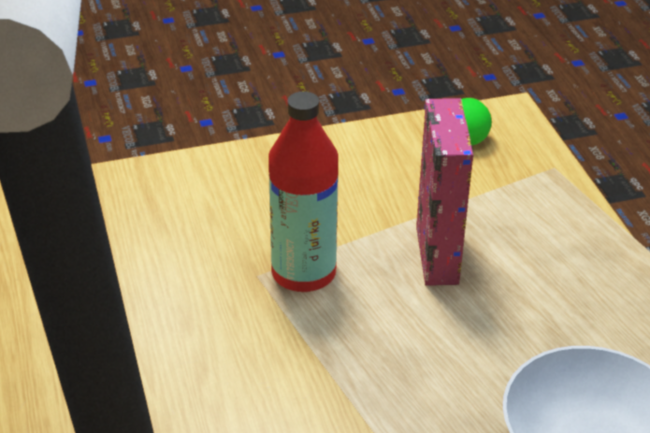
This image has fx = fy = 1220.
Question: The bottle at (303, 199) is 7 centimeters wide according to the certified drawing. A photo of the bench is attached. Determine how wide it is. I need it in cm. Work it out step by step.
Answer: Real size = 7.0 cm (your figure)
No estimate is needed, so the answer is 7.0 cm.
